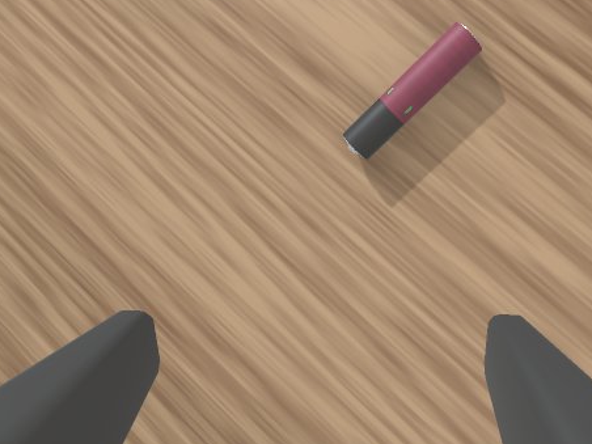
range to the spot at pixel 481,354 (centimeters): 14
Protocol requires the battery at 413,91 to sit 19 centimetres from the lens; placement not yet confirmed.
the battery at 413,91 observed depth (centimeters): 13
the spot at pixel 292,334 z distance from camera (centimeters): 16
